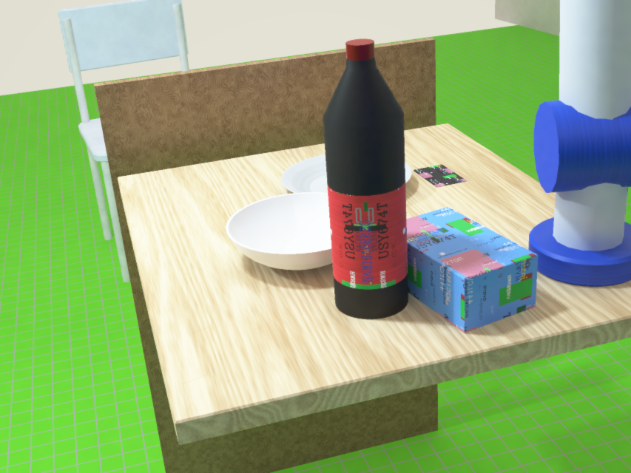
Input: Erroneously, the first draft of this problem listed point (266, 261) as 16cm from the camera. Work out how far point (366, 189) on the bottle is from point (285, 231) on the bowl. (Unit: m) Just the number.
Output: 0.302
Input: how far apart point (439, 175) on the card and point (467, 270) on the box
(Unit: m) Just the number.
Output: 0.462
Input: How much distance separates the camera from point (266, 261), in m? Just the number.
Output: 1.05
